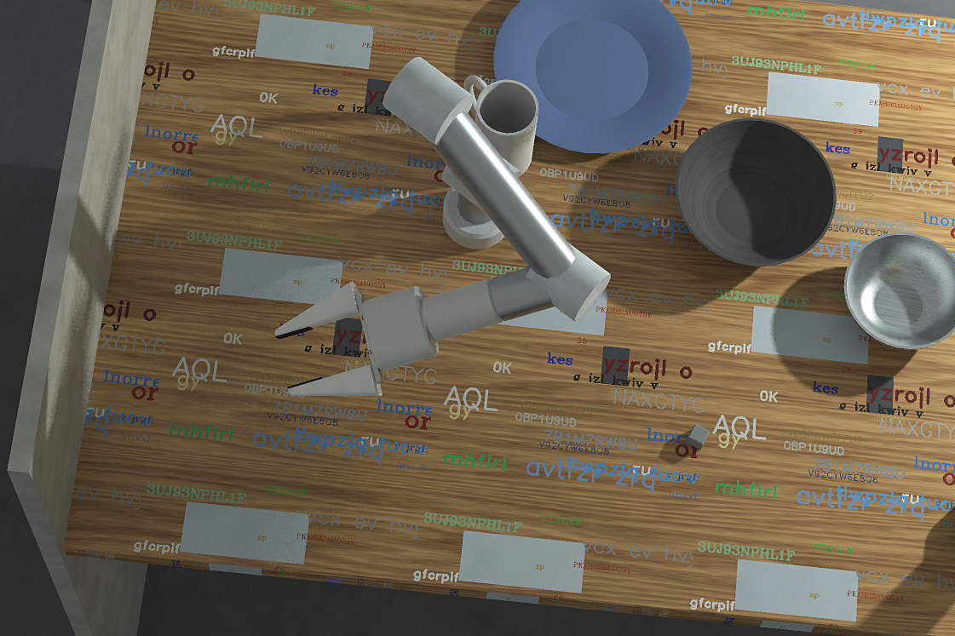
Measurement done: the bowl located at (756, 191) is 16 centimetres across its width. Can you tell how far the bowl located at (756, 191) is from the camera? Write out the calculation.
Actual size = 16.0 cm, as given
Endpoints: (675, 192), (836, 192)
Size in pixels = 836 - 675 = 161 px
Focal length ≈ 2530 px
Distance = focal length * actual size / size in pixels = 2530 * 16.0 / 161 = 251.4 cm
